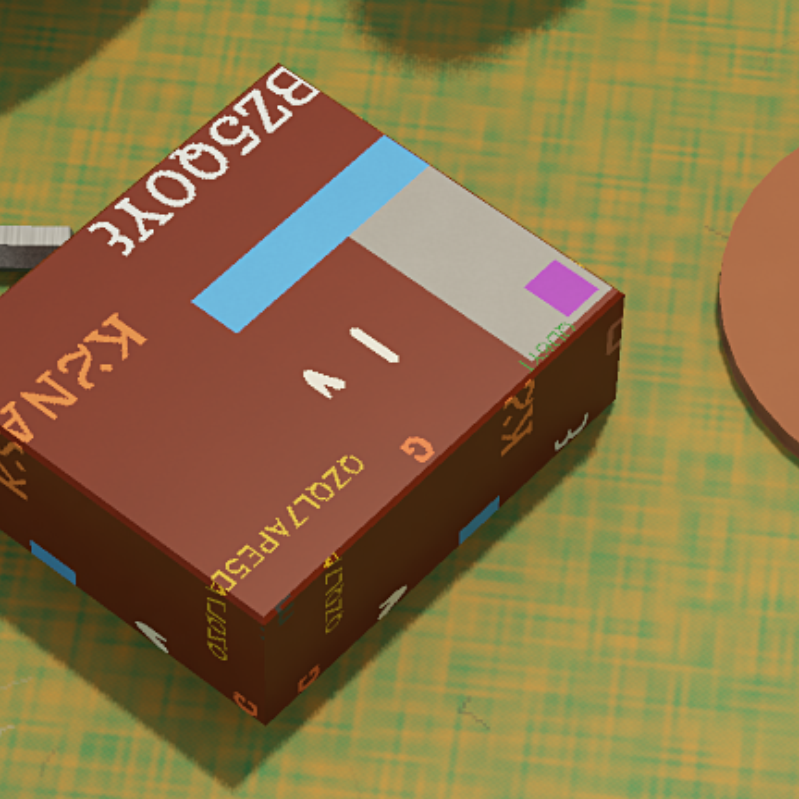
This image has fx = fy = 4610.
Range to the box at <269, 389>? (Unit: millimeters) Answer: 725
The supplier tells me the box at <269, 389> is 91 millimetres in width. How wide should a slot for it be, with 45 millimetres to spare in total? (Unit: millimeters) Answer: 136
